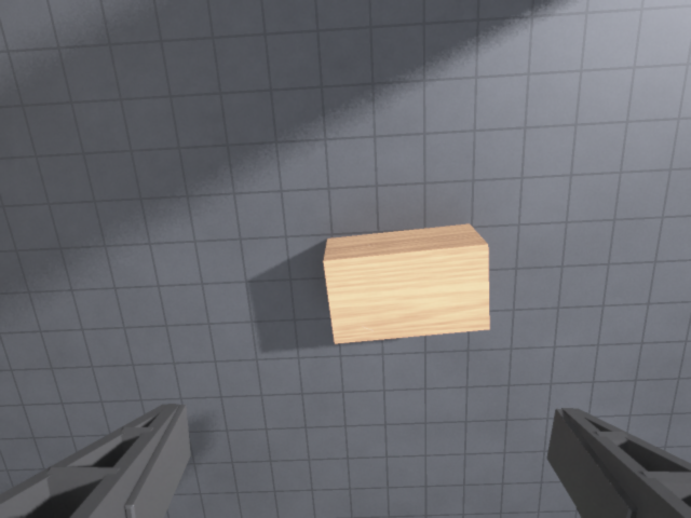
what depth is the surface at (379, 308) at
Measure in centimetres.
19.4
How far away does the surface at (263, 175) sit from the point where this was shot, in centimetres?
20.9
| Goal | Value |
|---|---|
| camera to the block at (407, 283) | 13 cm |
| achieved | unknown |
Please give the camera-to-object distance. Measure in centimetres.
19.1
